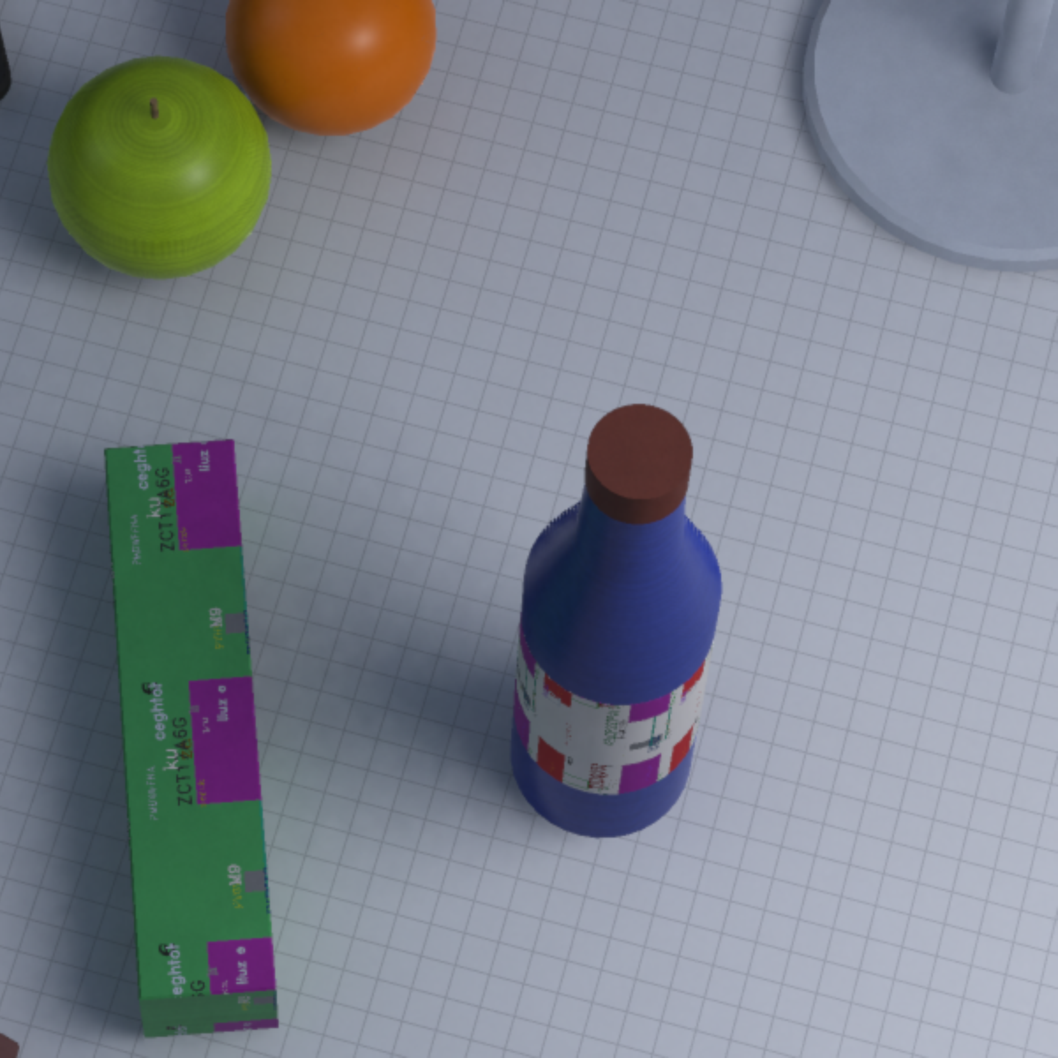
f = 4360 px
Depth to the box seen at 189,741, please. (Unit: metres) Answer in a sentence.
The box seen at 189,741 sits 1.4 m from the camera.
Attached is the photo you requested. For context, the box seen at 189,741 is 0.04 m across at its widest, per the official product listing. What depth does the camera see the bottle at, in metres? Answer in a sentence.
The bottle is at a depth of 1.23 m.
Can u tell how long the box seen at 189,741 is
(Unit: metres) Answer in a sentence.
The overall length of the box seen at 189,741 works out to 0.19 m.
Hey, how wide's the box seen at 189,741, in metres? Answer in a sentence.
The box seen at 189,741 measures 0.04 m across.
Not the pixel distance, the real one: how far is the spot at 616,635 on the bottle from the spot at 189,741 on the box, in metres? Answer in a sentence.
A straight line from the spot at 616,635 on the bottle to the spot at 189,741 on the box would be 0.17 m long.
